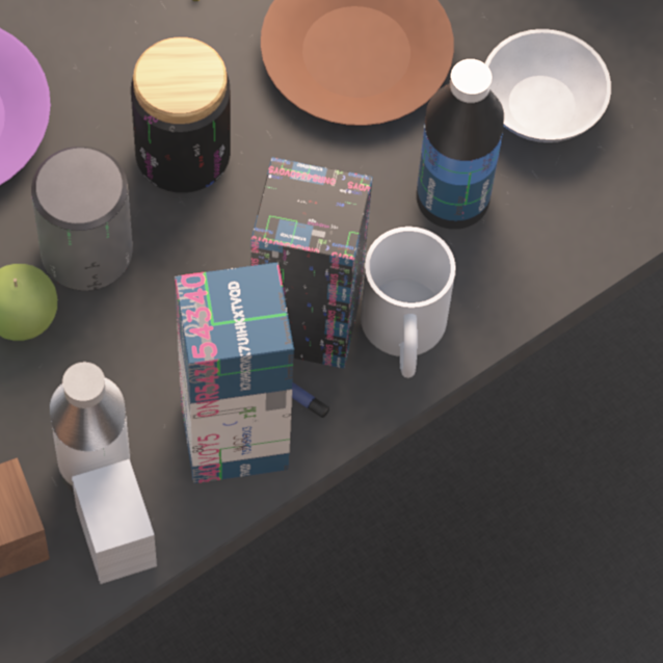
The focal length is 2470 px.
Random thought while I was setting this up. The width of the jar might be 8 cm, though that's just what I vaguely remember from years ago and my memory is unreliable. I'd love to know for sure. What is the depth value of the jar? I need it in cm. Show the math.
Actual size ≈ 7.7 cm
Edges: (132, 115), (230, 115)
Size in pixels = 230 - 132 = 98 px
Depth = focal length * actual size / size in pixels = 2470 * 7.7 / 98 = 194.1 cm
